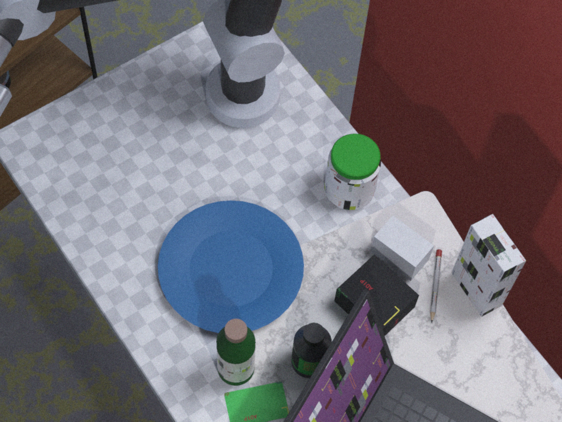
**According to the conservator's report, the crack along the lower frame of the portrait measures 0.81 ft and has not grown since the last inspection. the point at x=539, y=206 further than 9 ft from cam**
No

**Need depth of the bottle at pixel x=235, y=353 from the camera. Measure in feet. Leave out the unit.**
5

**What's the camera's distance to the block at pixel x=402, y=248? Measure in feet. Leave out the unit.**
6

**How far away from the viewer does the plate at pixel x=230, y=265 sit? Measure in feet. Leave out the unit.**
6

